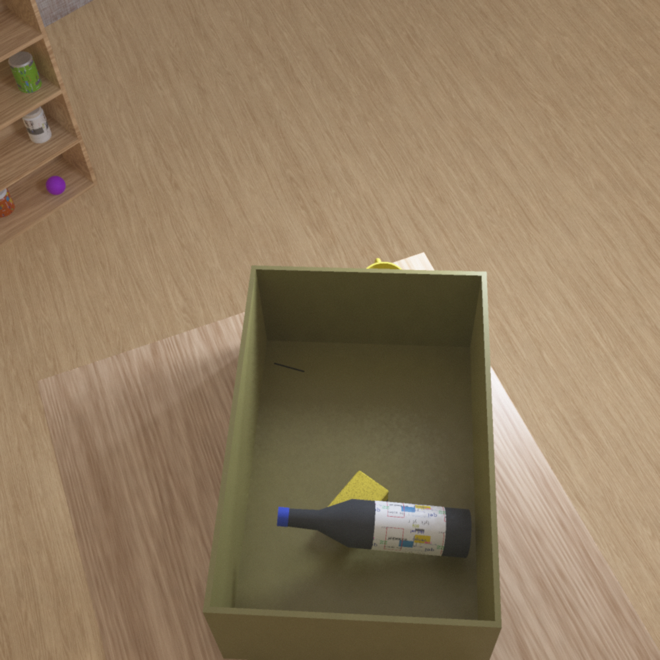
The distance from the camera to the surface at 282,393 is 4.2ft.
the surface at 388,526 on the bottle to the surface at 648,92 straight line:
6.5ft.
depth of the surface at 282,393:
4.2ft.
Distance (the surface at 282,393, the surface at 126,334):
3.4ft.
